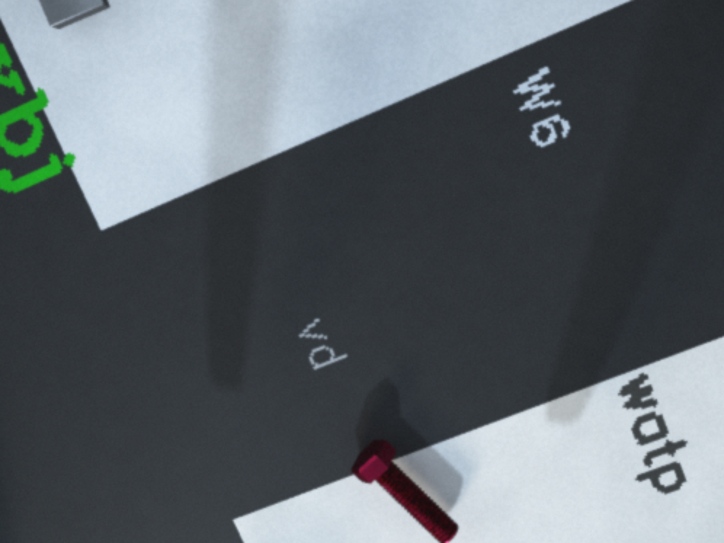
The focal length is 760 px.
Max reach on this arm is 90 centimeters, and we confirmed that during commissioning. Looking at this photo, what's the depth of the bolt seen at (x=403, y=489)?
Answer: approximately 16.7 centimeters
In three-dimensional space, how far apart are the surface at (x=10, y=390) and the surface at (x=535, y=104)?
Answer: approximately 13.2 centimeters
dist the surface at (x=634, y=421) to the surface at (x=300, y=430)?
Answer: approximately 7.4 centimeters
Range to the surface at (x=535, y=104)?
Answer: approximately 15.9 centimeters
